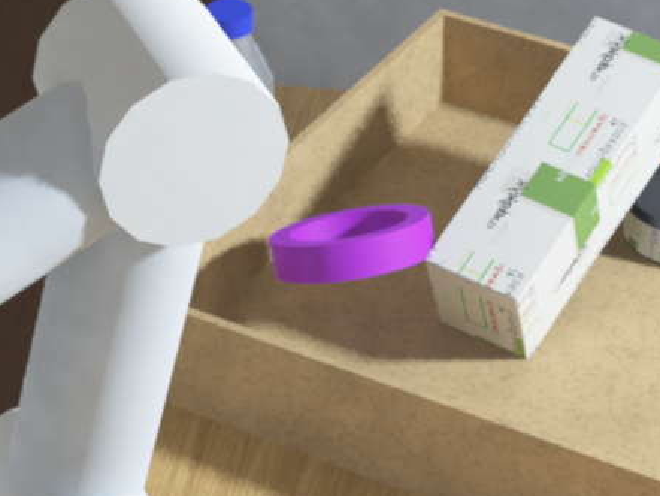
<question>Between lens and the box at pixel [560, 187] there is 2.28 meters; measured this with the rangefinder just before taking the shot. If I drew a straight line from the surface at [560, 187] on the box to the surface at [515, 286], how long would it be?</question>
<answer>0.1 meters</answer>
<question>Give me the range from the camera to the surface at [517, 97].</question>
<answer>2.58 meters</answer>
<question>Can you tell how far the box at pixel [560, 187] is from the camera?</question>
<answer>2.28 meters</answer>
